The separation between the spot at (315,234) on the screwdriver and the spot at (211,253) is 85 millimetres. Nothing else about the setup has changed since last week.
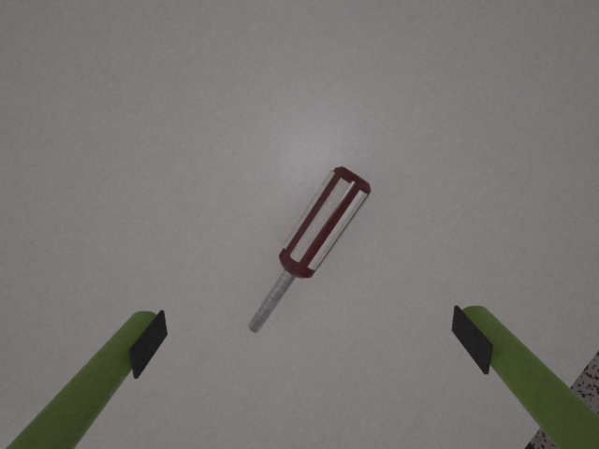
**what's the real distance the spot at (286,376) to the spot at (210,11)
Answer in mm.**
265 millimetres

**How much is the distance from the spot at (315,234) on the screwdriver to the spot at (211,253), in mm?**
85 millimetres

